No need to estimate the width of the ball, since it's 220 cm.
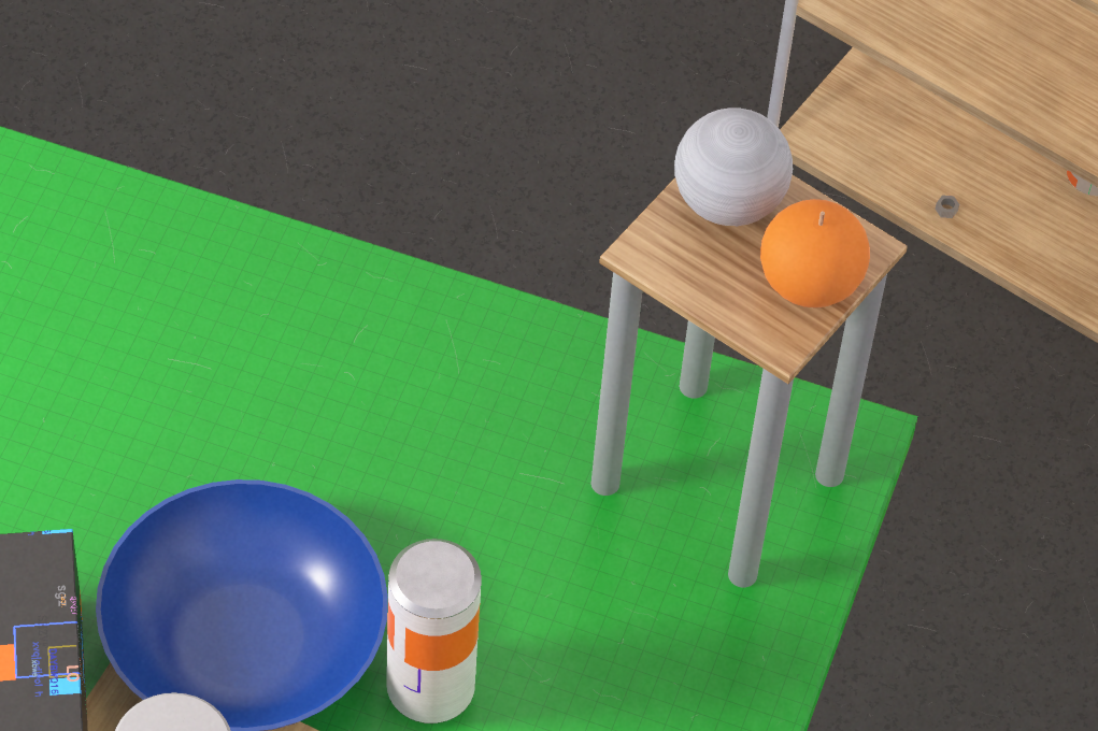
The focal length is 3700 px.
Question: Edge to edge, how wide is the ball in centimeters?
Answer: 220 cm can't be right. It looks like about 6 cm.

